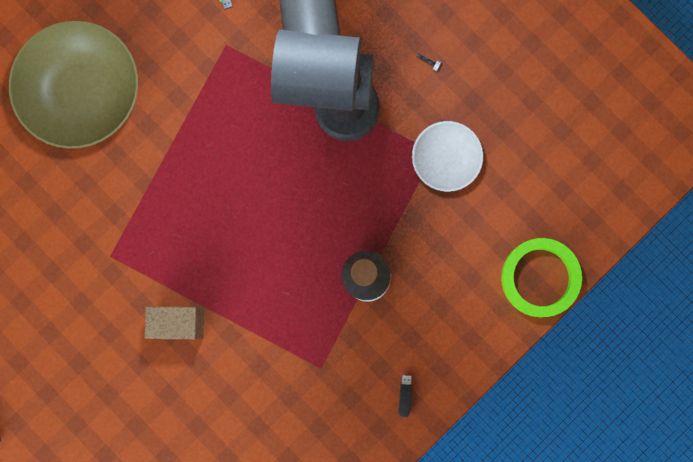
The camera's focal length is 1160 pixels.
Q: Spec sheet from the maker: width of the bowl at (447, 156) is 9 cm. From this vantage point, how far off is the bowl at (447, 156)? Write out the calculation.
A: True size ≈ 9.0 cm (from the question)
Opposite edges: (422, 131), (472, 181)
Apparent size = √((472 − 422)² + (181 − 131)²) = 71 px
Distance = focal length × true size ÷ apparent size = 1160 × 9.0 ÷ 71 = 147.0 cm
